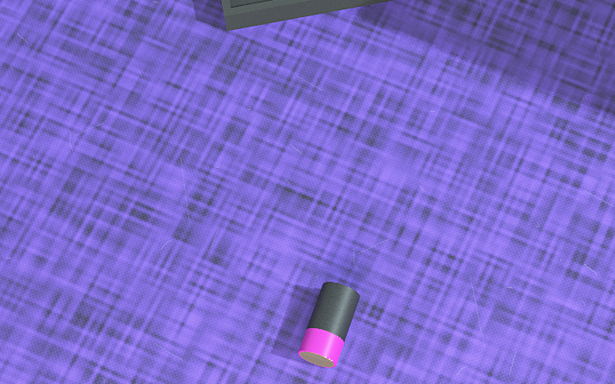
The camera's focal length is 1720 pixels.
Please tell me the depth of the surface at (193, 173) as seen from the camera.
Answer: Around 1180mm.
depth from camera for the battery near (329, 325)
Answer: Around 1103mm.
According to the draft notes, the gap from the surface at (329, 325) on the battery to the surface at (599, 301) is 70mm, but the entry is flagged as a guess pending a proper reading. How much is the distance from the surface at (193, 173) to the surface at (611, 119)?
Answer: Around 290mm.
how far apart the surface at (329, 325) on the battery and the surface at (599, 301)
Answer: Around 181mm.
